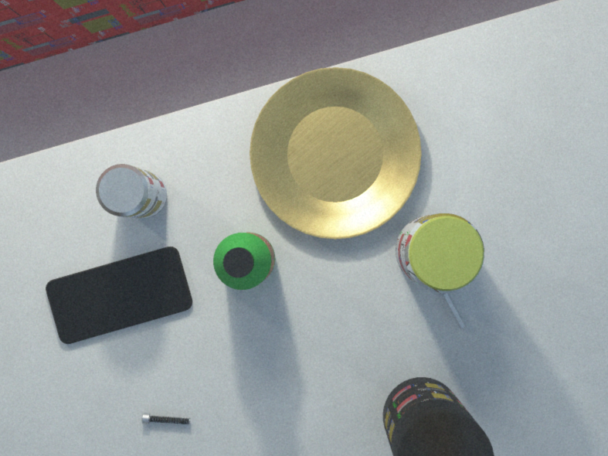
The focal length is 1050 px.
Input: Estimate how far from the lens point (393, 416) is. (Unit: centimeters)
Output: 106.7 cm
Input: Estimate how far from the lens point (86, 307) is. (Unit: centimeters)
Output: 117.7 cm
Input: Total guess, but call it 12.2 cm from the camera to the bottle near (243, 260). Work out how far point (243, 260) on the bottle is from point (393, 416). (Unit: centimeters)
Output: 22.2 cm
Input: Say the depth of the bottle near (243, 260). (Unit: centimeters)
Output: 102.9 cm
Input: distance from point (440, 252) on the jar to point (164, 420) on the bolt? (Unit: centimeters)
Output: 37.7 cm
